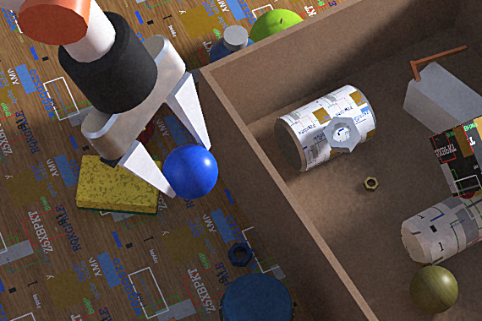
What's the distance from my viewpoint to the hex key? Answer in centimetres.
172 centimetres.
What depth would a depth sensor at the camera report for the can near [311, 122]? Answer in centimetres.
166 centimetres.
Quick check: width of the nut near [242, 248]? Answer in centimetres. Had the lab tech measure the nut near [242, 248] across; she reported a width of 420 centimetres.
420 centimetres can't be right. It looks like about 3 centimetres.
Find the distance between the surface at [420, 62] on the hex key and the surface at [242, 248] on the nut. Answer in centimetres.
33 centimetres.
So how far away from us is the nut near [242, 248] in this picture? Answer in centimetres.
165 centimetres.
